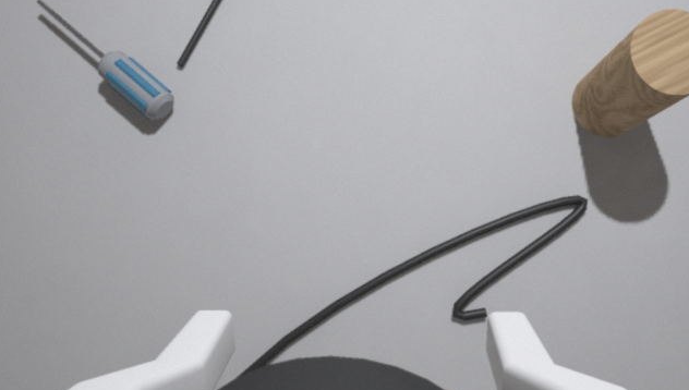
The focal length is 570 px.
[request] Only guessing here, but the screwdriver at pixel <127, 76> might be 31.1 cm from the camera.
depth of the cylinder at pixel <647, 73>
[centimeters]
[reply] roughly 27.4 cm
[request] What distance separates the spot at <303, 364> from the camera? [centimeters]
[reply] roughly 8.3 cm
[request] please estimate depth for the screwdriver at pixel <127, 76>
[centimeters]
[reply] roughly 35.8 cm
